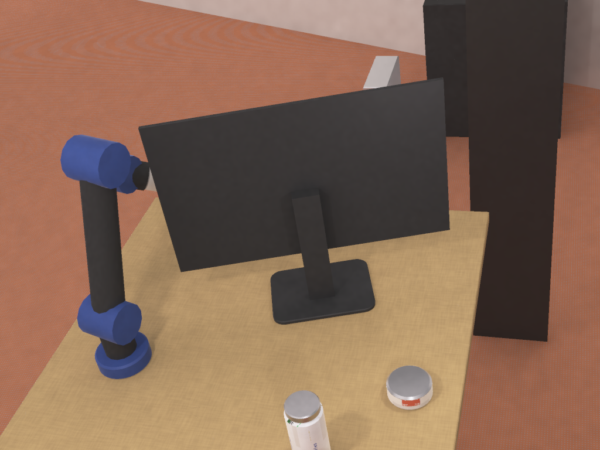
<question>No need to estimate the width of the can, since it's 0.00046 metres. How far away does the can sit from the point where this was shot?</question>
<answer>Depth: 1.55 metres.</answer>
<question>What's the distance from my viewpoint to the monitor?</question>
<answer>Its depth is about 1.67 metres.</answer>
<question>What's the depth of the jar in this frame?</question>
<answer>1.4 metres or so.</answer>
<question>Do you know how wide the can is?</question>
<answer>It looks closer to 0.08 metres, so I'd double-check that 0.00046 metres.</answer>
